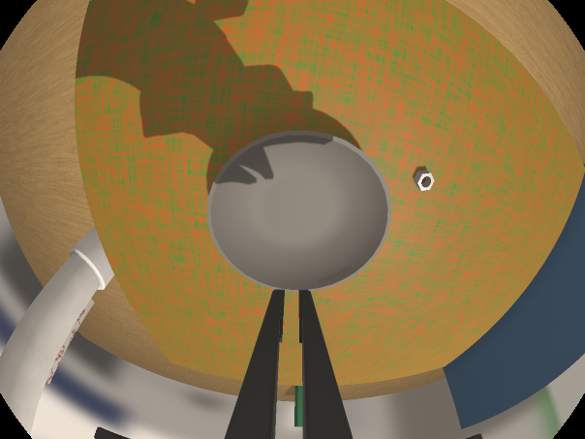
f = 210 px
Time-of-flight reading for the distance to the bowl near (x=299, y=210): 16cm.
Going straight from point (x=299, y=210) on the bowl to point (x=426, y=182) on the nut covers 10.7cm.
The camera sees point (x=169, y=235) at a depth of 17.9cm.
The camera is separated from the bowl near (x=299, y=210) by 16cm.
